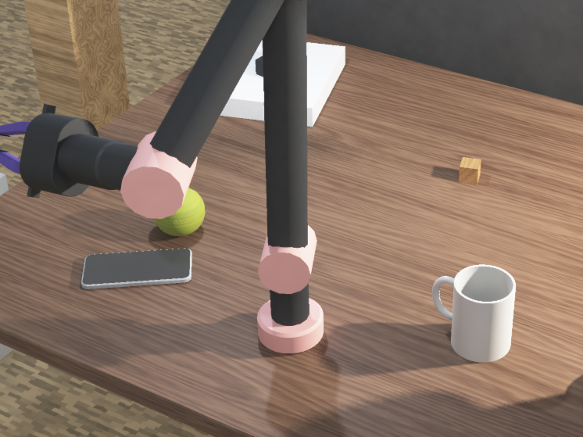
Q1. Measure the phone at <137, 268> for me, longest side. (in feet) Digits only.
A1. 0.5

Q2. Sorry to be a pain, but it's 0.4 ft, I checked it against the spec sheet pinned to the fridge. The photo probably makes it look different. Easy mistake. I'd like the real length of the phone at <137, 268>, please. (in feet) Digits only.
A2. 0.4

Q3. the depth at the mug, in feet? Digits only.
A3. 4

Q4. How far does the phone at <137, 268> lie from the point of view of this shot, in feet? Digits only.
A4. 4.4

